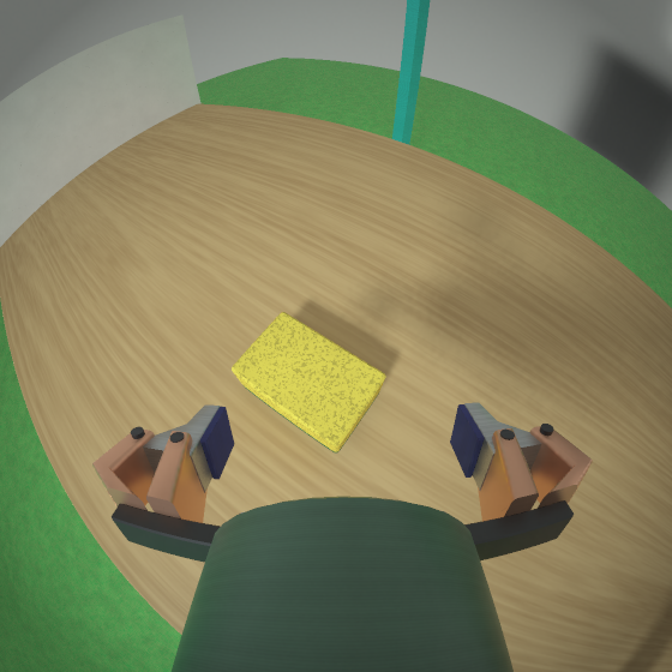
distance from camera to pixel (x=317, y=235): 358 mm
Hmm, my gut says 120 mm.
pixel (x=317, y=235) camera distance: 358 mm
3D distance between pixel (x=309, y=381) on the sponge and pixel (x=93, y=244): 443 mm
